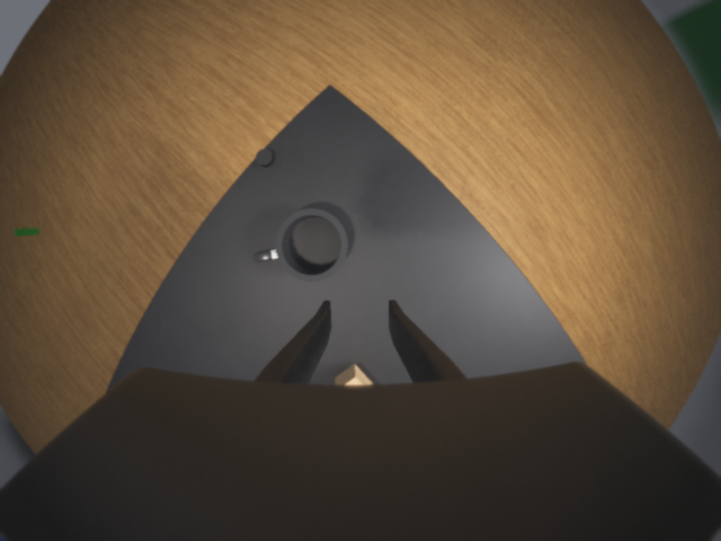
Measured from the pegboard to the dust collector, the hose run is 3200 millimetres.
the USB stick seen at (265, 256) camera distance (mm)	400
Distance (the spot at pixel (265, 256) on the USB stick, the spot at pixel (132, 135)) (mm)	1566
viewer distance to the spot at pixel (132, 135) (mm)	1167
